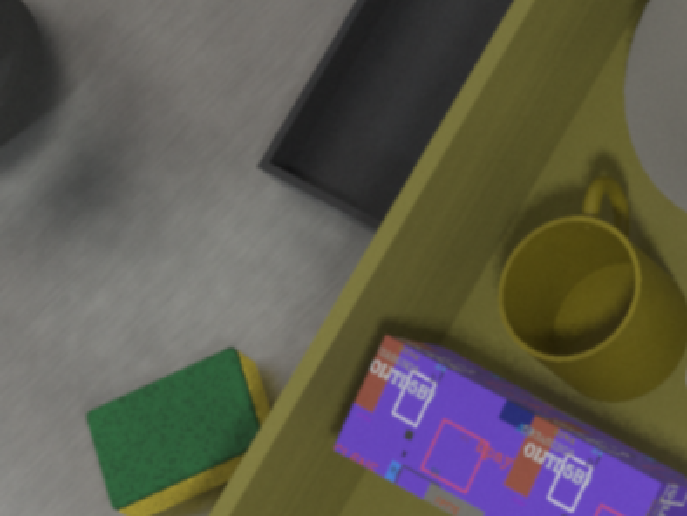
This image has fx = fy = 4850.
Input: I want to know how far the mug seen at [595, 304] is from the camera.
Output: 2.94 m
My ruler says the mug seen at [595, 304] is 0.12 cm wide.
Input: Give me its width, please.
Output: That 0.12 cm doesn't fit this picture. I'd estimate 0.12 m.
